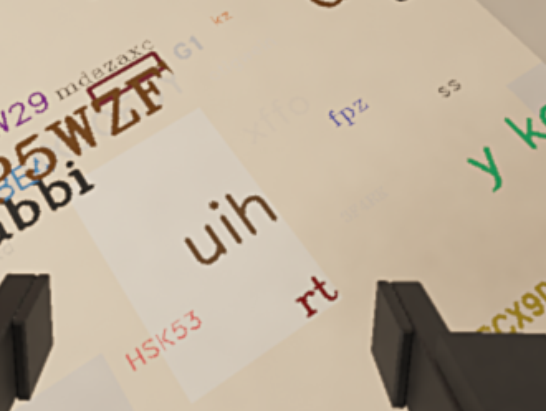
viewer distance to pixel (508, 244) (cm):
18.3
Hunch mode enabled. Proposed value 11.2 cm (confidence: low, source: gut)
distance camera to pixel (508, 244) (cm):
18.3
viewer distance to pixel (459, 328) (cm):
17.5
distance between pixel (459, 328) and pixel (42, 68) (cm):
13.8
